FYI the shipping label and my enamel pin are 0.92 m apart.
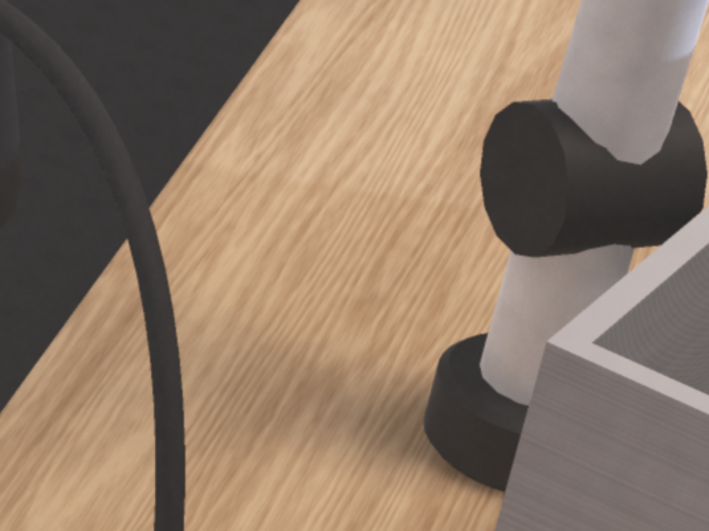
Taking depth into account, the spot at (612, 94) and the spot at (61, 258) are 1.89 m apart.
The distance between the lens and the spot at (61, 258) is 3.64 m.
